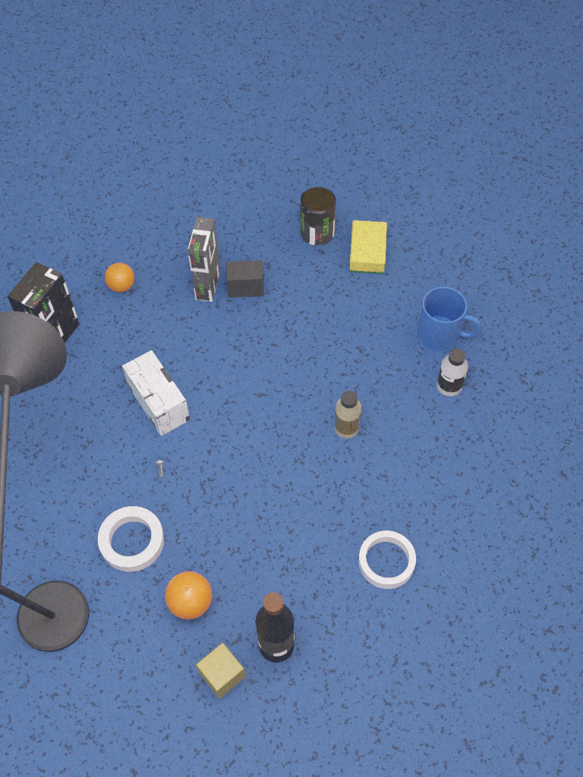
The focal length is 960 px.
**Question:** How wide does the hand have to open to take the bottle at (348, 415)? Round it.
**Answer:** It's about 4cm across.

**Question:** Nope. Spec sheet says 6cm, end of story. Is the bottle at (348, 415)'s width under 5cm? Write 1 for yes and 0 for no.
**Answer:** 0

